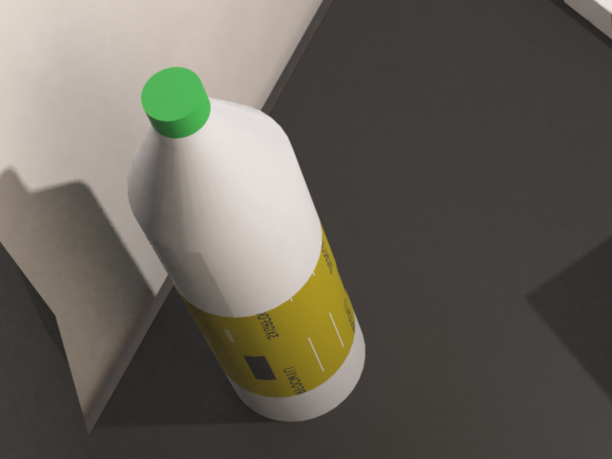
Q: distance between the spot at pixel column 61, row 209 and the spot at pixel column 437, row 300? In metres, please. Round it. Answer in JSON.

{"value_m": 0.25}

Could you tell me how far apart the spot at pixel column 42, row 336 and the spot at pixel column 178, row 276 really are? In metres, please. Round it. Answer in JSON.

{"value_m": 0.1}

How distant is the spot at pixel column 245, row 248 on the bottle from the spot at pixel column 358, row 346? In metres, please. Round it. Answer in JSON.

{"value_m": 0.21}

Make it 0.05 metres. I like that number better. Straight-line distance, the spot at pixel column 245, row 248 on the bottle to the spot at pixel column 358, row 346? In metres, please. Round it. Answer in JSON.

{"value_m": 0.21}

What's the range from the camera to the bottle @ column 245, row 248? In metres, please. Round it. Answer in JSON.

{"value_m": 0.85}

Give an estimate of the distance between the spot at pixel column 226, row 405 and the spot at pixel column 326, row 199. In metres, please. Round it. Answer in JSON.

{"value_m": 0.15}

